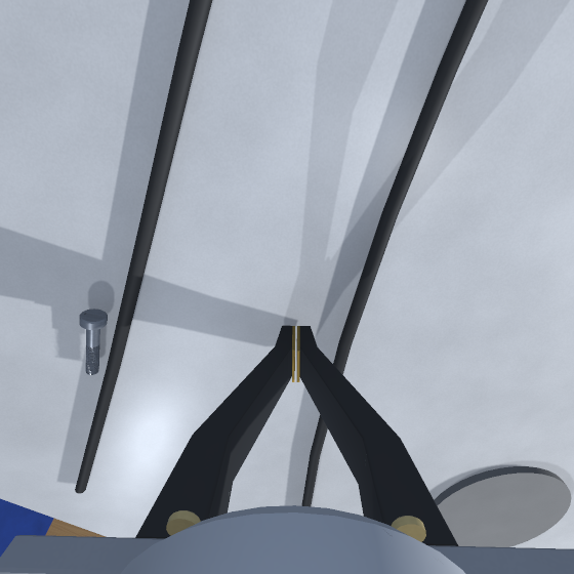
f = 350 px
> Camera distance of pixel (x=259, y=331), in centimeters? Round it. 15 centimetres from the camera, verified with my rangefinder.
15 centimetres
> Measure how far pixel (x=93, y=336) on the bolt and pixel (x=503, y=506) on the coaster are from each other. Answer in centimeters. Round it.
26 centimetres
